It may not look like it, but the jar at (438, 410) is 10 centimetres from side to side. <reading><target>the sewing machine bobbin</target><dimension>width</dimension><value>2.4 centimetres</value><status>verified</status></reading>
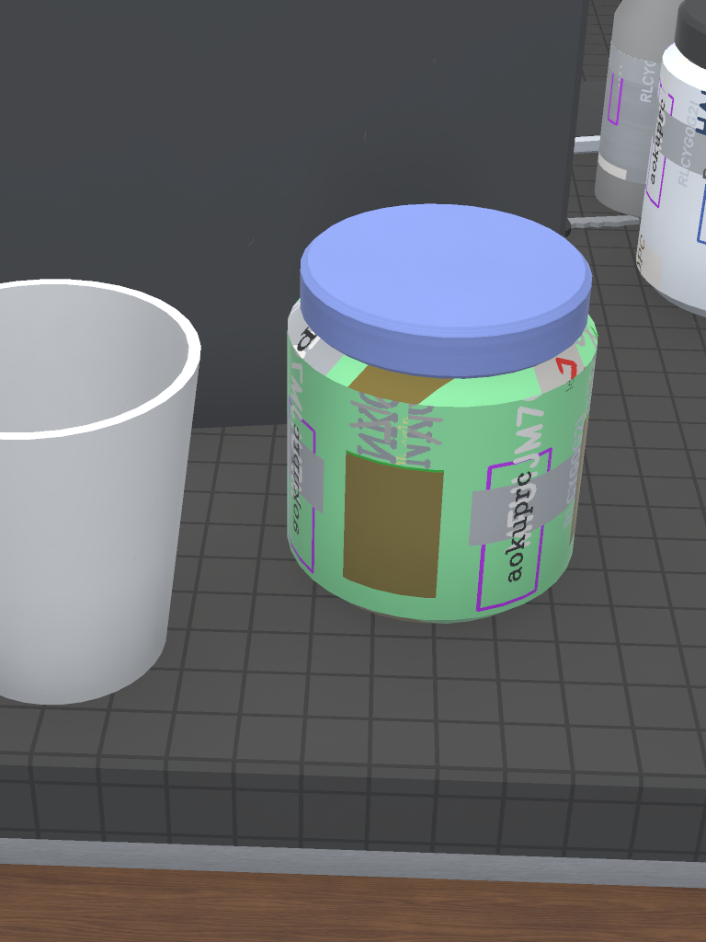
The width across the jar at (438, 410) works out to 10 centimetres.
